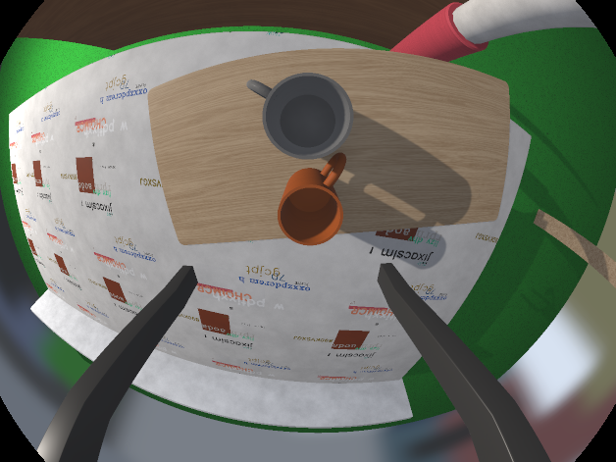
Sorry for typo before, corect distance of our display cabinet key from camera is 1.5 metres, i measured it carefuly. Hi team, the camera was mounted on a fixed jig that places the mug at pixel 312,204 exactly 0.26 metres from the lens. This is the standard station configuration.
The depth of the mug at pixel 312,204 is 0.26 metres.
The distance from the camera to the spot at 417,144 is 0.228 metres.
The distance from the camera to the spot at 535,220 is 0.817 metres.
